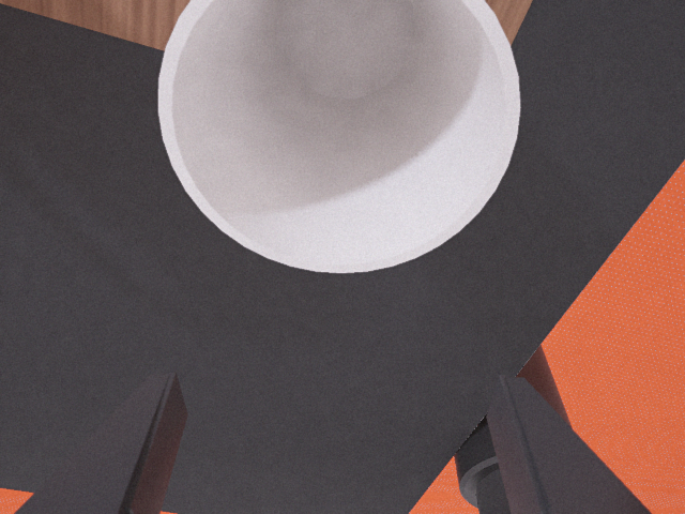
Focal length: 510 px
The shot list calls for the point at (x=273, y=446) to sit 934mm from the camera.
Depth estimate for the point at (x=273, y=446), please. 370mm
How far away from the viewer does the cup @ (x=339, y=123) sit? 190mm
